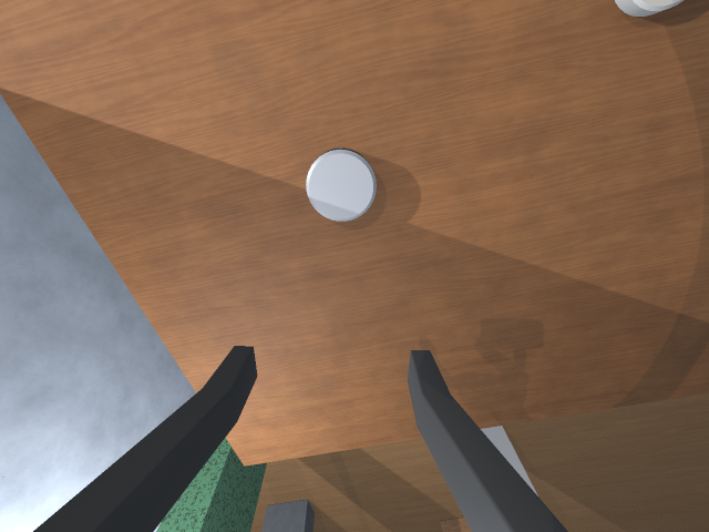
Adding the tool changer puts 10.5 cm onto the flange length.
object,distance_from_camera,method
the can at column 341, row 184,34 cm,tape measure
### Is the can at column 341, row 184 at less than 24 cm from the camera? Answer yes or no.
No

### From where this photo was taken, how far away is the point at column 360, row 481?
Roughly 188 cm

